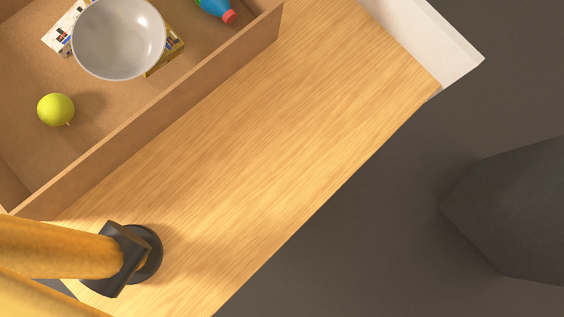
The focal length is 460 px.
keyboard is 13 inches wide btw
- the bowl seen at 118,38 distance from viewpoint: 33.7 inches
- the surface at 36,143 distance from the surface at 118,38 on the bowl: 11 inches
